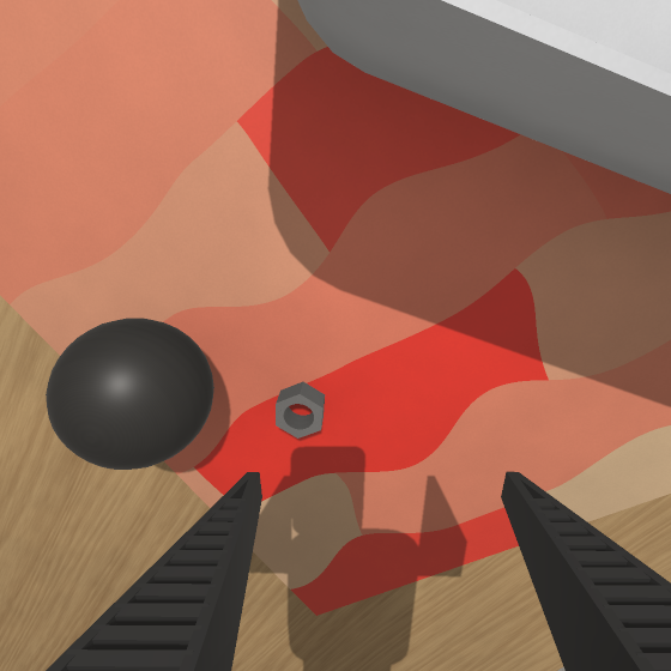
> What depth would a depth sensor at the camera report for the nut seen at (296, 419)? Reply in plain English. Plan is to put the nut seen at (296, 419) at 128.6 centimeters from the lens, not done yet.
I'd estimate 17.6 centimeters.
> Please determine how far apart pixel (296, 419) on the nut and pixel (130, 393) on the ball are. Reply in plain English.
roughly 7.2 centimeters
